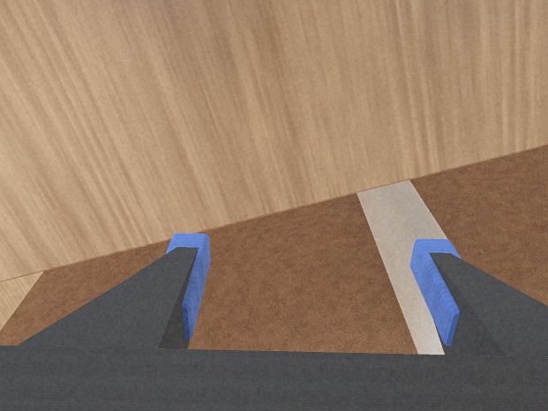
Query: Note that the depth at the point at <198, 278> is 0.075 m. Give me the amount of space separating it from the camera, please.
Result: That's 0.075 m.
